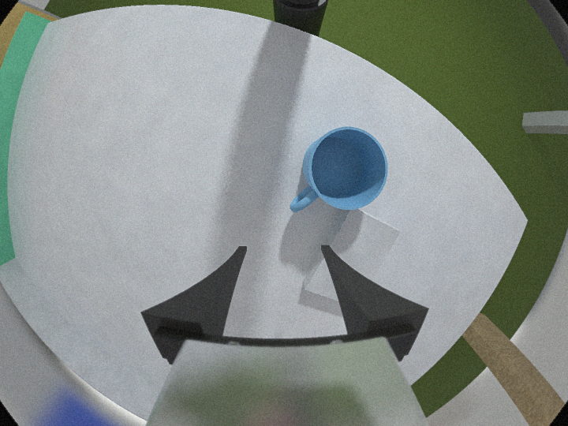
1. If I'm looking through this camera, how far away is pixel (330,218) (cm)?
30.7 cm.
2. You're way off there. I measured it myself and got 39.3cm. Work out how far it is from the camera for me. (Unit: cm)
39.3 cm.
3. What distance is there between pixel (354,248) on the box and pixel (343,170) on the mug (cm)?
14.2 cm.
